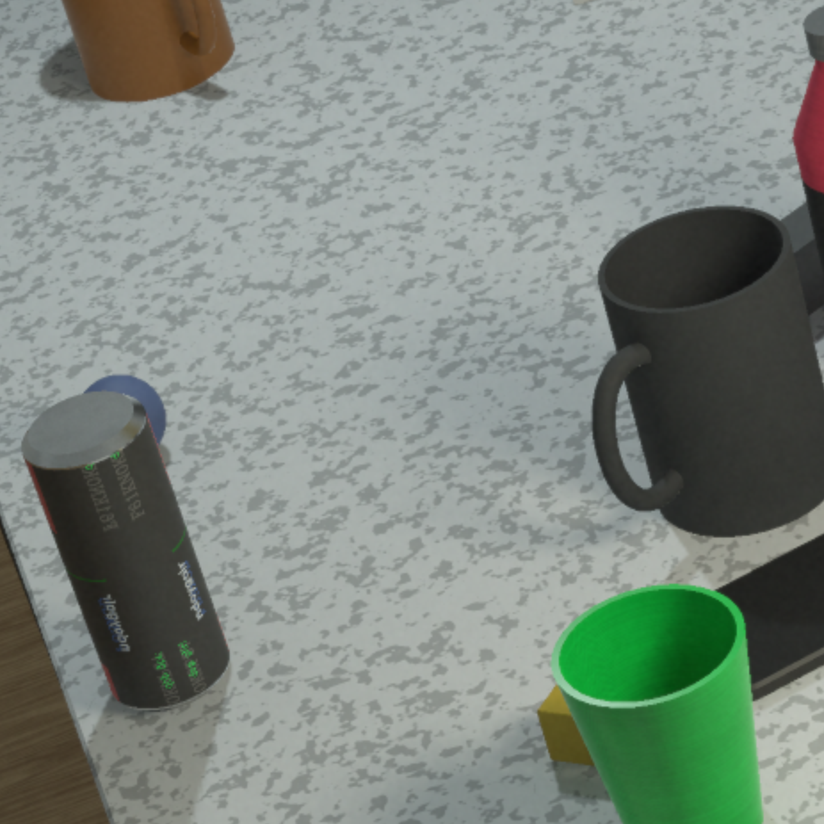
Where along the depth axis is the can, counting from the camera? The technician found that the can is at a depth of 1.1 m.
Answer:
1.1 m
